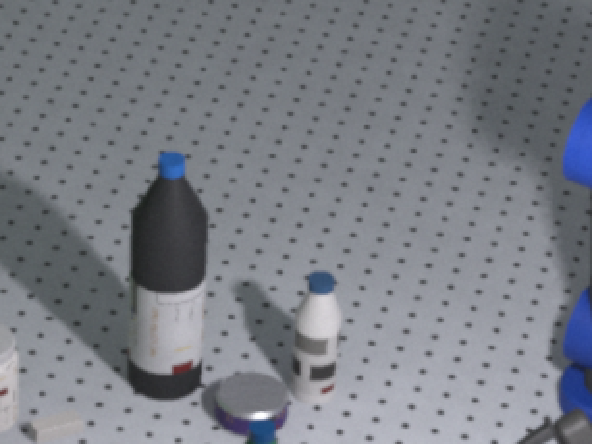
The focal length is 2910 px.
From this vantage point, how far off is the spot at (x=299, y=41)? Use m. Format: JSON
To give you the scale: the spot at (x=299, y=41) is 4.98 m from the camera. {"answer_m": 4.98}
